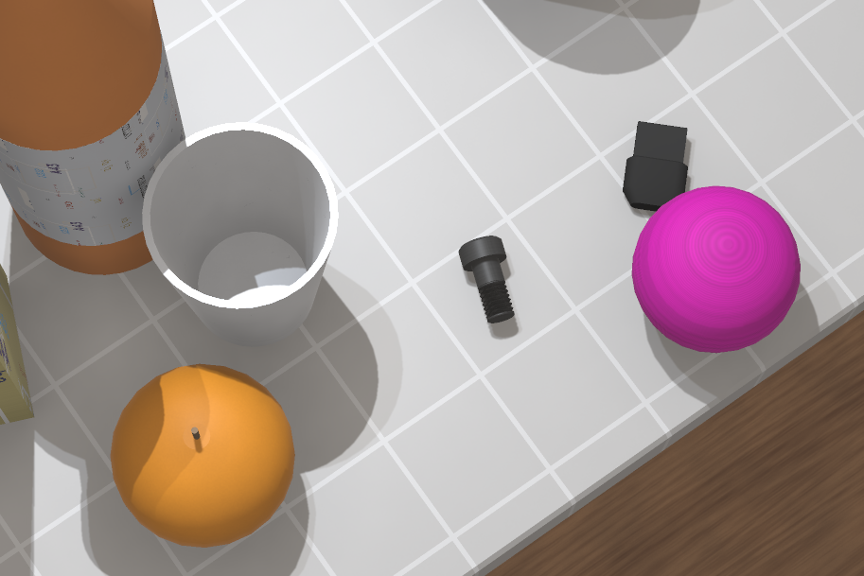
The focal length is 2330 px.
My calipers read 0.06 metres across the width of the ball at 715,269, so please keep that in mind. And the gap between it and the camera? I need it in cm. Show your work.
True span ≈ 6.0 cm, as given
Edge pixels: (632, 269), (800, 269)
Span in the image = 800 - 632 = 168 px
Depth = focal length * true span / span in the image = 2330 * 6.0 / 168 = 83.2 cm
